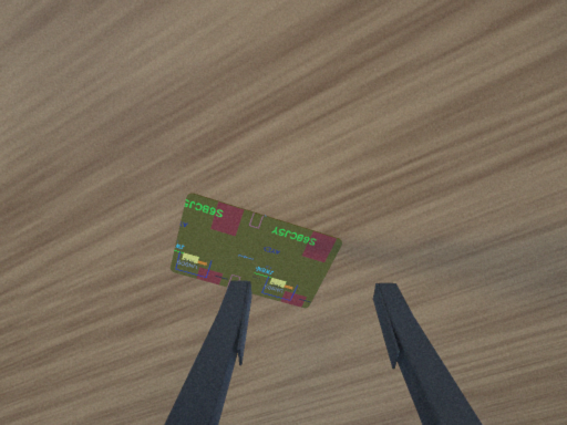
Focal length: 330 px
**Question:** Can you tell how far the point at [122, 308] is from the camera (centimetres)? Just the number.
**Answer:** 20.7

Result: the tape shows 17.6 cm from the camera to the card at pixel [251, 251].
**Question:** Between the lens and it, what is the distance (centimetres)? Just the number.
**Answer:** 17.6

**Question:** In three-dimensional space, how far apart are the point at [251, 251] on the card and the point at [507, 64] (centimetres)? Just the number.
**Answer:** 14

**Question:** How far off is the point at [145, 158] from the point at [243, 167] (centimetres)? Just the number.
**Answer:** 4.5

